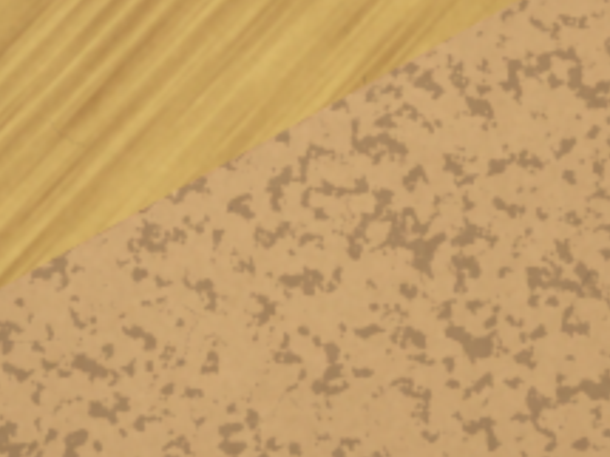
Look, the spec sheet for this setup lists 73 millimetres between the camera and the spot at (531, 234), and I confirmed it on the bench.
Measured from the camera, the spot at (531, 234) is 73 millimetres away.
